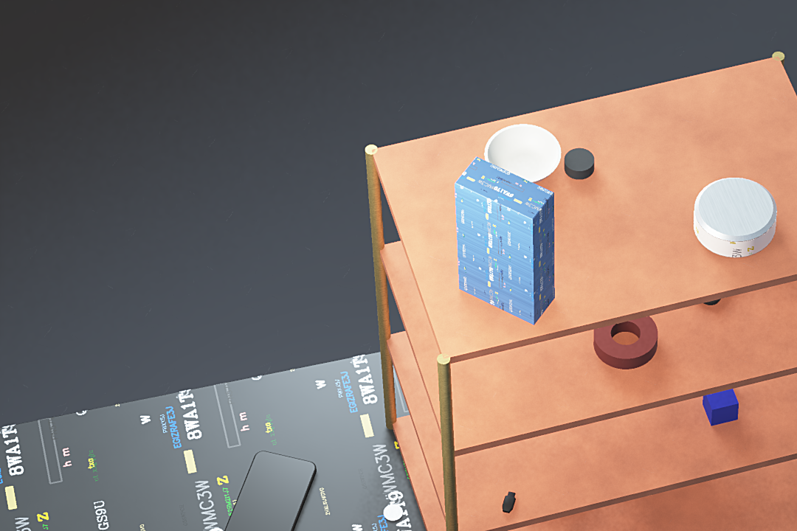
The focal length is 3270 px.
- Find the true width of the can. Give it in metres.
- 0.08 m
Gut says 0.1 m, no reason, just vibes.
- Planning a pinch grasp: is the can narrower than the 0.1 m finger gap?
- Yes.
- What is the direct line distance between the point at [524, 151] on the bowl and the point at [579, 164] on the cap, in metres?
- About 0.06 m apart.
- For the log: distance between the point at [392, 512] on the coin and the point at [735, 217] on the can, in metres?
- approx 0.66 m
